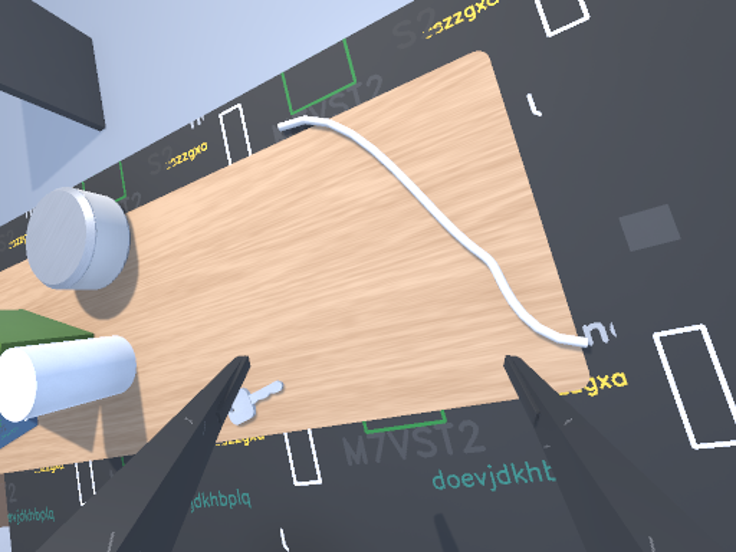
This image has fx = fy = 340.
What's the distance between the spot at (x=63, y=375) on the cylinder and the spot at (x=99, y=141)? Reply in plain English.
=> Straight-line distance, the spot at (x=63, y=375) on the cylinder to the spot at (x=99, y=141): 1512 mm.
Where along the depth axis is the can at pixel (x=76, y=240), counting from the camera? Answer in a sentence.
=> Measured from the camera, the can at pixel (x=76, y=240) is 270 mm away.
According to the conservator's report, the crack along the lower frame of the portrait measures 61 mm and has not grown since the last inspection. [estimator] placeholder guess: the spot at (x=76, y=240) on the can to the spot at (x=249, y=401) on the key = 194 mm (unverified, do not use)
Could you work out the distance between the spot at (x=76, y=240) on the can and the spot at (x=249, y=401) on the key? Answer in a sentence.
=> The segment joining the spot at (x=76, y=240) on the can and the spot at (x=249, y=401) on the key has a length of 187 mm.
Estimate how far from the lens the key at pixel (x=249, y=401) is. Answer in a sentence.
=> Relative to the camera, the key at pixel (x=249, y=401) sits at a depth of 247 mm.
